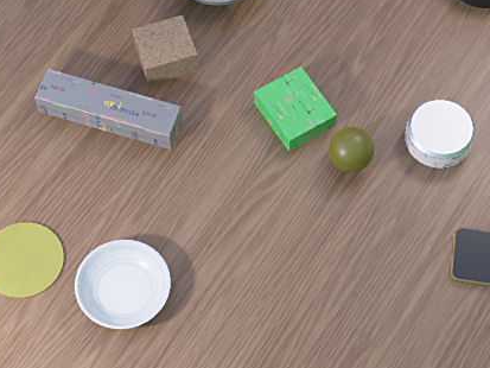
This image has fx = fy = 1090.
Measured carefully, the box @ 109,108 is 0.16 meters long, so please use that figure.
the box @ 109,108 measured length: 0.16 meters.
